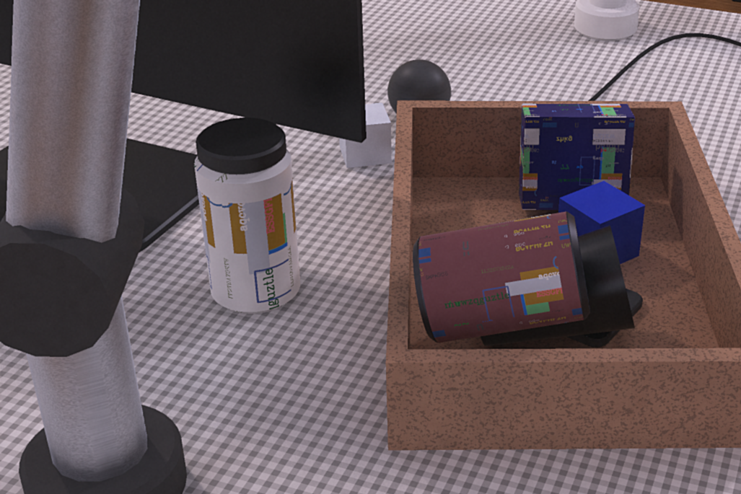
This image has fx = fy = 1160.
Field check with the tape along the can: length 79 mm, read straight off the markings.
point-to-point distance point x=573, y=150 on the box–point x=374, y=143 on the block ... 145 mm
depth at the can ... 546 mm
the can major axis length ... 79 mm
